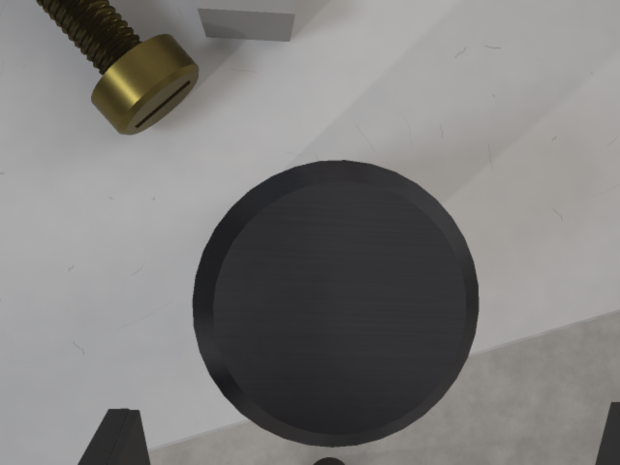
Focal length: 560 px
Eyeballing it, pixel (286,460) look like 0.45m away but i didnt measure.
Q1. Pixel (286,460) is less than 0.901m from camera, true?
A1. No

